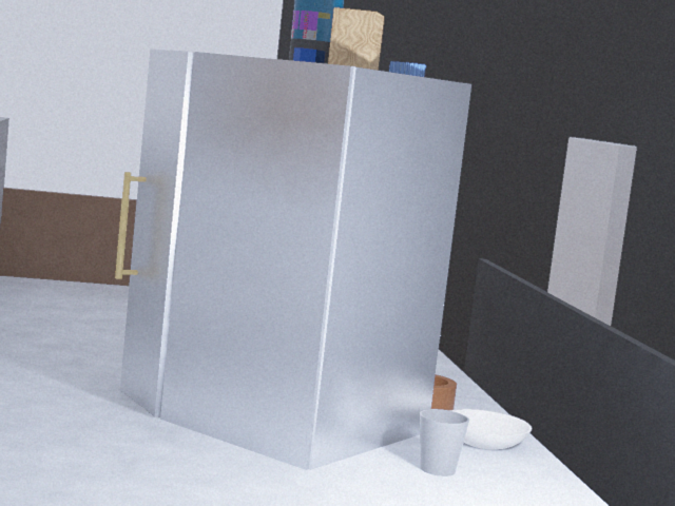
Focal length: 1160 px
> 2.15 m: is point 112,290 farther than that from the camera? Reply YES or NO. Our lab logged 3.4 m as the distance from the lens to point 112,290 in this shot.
YES
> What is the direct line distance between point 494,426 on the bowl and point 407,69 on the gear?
I get 0.74 m.
